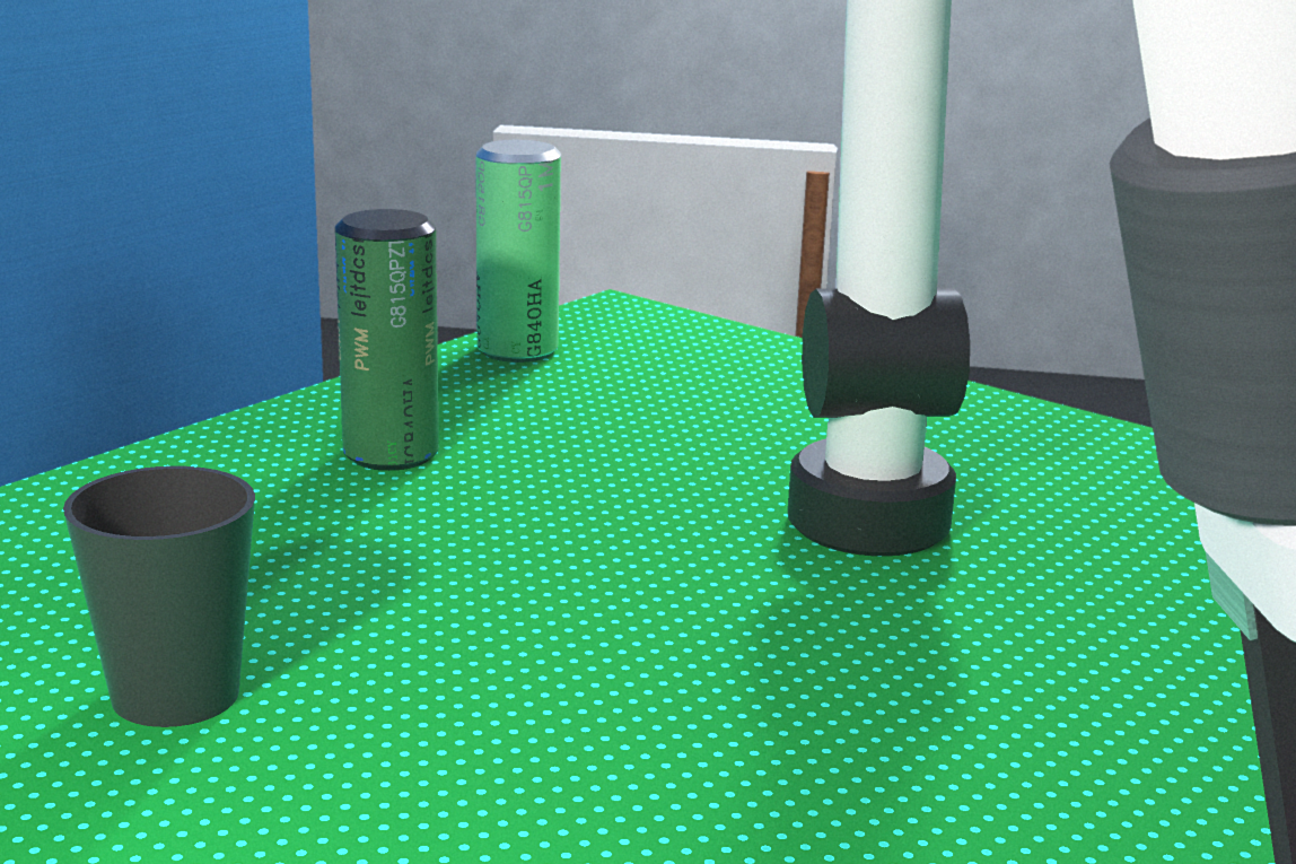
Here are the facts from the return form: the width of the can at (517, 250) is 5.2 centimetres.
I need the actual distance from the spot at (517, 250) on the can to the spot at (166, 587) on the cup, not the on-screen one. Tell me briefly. Straight line: 48.1 centimetres.
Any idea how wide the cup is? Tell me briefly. 6.3 centimetres
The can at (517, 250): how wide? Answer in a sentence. That's given as 5.2 centimetres.
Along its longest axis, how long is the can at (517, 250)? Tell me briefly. 13.9 centimetres end to end.
